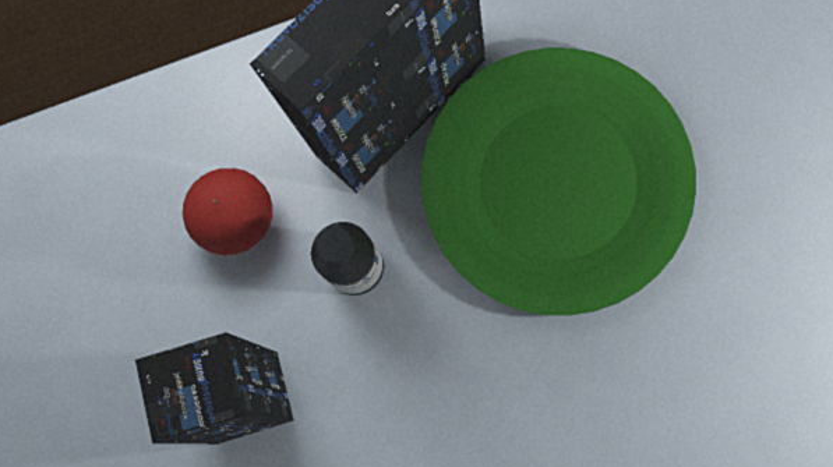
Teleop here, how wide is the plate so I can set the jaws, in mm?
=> 267
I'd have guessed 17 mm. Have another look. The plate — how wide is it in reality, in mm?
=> 267
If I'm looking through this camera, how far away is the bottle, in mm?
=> 999
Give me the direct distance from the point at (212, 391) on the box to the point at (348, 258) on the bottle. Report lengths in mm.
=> 166
